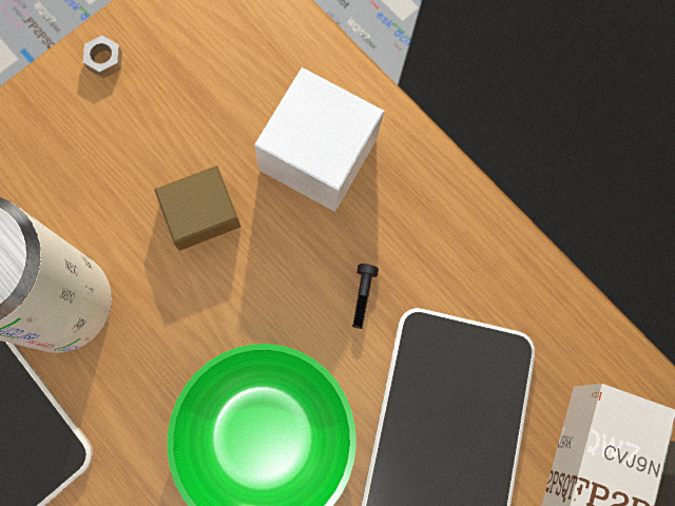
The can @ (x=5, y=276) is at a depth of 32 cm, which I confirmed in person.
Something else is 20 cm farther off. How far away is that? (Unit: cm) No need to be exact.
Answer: 52 cm
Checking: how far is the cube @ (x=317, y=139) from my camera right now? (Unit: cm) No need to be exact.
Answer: around 43 cm
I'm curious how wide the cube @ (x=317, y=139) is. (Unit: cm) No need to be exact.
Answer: around 5 cm
